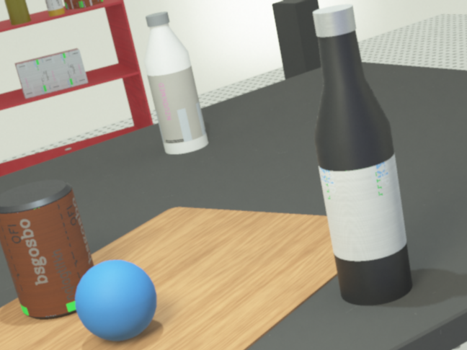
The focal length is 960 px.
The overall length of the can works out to 12 cm.
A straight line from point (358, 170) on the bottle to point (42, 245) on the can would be 29 cm long.
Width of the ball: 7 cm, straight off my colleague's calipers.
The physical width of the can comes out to 8 cm.
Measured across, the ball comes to 7 cm.
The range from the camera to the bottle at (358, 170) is 79 cm.
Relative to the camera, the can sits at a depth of 91 cm.
